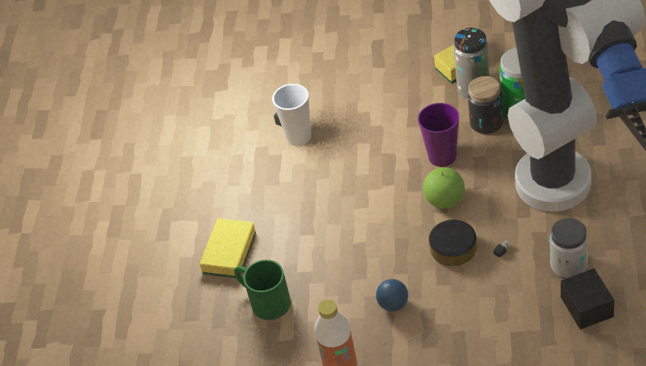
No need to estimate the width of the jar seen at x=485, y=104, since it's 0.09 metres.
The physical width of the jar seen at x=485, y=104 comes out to 0.09 metres.
